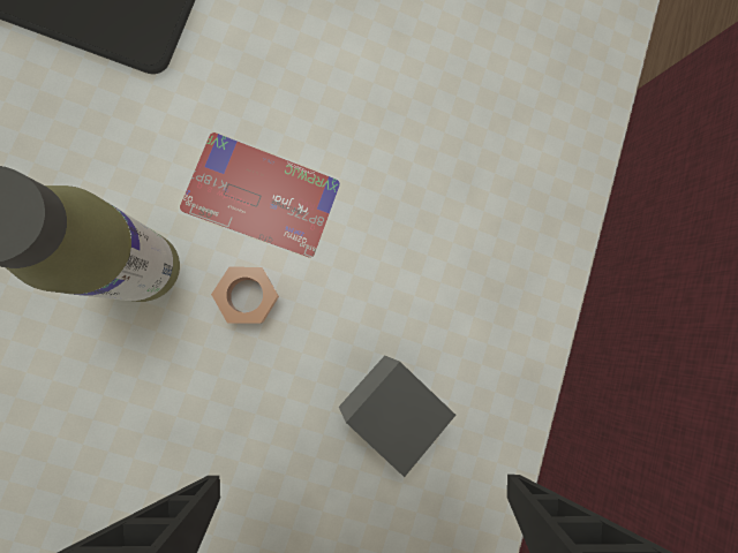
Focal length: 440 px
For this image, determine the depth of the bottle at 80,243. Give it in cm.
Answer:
15.5 centimetres
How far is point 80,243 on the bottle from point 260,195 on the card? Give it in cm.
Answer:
12.9 centimetres
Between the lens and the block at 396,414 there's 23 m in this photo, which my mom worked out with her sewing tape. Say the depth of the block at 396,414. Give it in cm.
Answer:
About 23.1 centimetres, going by the photo. Is 23 m a typo?
